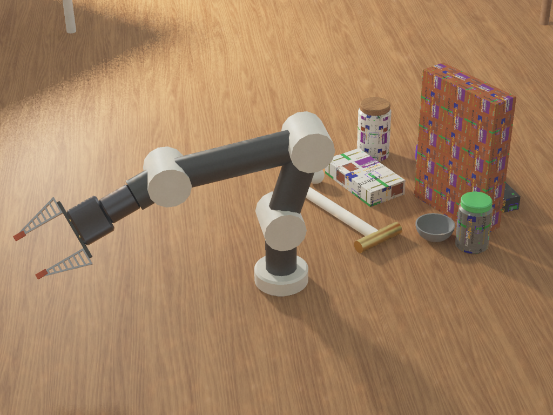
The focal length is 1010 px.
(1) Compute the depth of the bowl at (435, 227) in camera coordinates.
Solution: 2.1 m
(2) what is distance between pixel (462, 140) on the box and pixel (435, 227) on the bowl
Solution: 0.2 m
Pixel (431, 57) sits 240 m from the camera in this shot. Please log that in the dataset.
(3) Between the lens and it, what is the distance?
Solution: I think there's been a mix-up: it looks like 2.9 m, not 240 m.
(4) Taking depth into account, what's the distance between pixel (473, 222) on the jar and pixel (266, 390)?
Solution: 0.6 m
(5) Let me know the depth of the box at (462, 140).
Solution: 2.1 m
